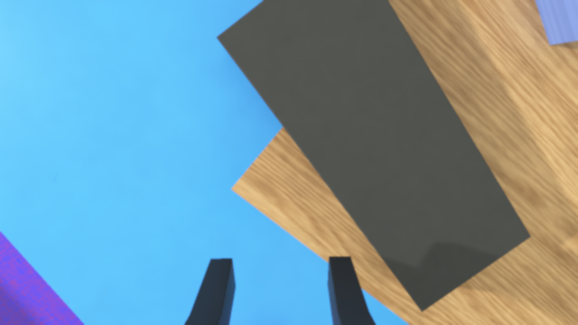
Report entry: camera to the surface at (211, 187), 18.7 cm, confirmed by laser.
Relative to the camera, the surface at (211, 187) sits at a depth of 18.7 cm.
